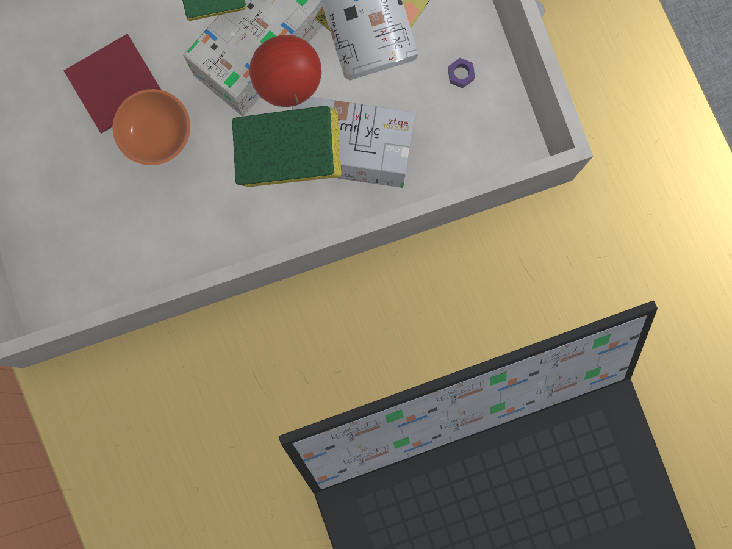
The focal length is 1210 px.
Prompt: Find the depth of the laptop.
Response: Depth: 1218 millimetres.

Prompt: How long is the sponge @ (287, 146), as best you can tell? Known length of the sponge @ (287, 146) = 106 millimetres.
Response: 106 millimetres end to end.

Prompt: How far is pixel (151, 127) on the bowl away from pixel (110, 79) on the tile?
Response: It comes to 67 millimetres.

